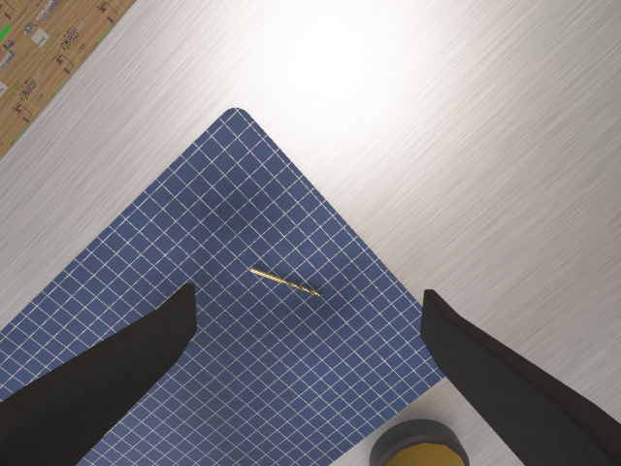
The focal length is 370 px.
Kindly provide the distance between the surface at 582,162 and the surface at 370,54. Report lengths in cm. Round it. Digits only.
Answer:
19
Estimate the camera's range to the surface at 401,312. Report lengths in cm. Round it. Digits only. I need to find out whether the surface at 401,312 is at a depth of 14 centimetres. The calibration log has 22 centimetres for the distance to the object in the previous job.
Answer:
31
